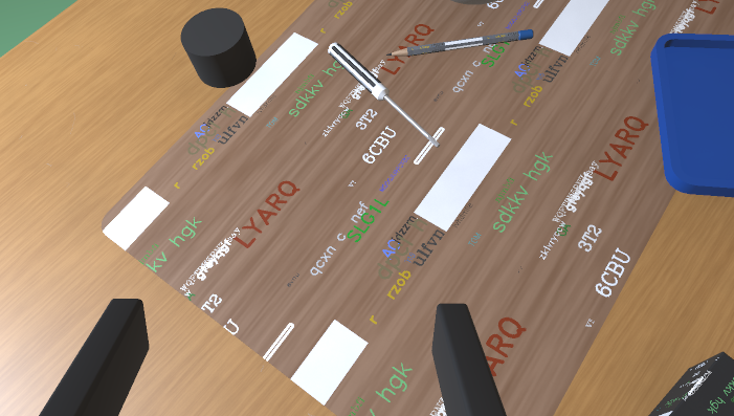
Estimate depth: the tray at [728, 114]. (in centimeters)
Around 38.1 cm
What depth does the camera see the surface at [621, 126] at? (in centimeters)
Around 38.7 cm
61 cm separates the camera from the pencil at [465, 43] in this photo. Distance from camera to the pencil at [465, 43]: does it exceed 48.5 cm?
Yes
